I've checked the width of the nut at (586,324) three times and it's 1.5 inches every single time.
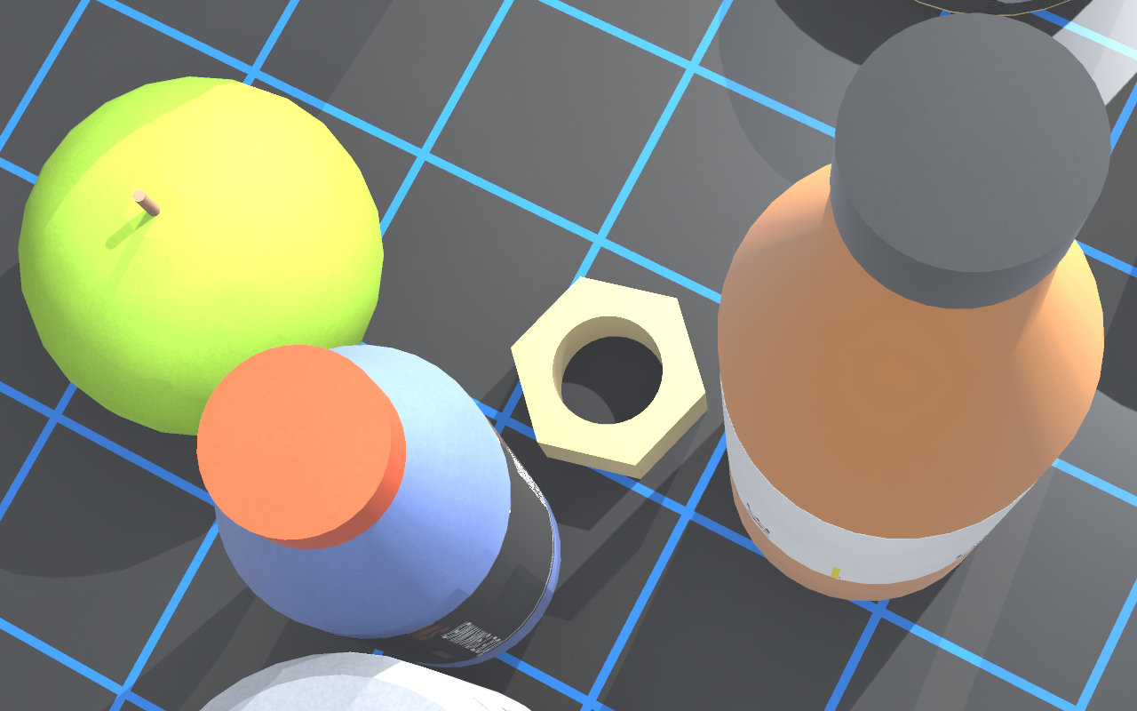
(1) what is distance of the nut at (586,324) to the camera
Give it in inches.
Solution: 17.1
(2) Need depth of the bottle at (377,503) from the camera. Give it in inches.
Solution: 11.6
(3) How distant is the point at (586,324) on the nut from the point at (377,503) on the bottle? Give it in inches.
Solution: 5.7
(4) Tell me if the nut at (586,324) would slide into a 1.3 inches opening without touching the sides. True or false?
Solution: false
